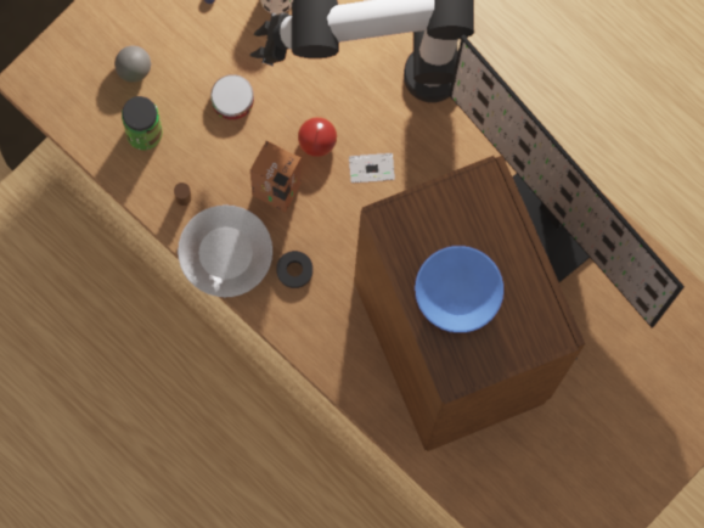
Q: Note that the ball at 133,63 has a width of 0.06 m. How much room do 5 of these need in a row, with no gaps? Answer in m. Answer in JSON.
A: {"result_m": 0.3}
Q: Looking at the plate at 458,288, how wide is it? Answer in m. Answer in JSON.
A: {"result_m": 0.13}
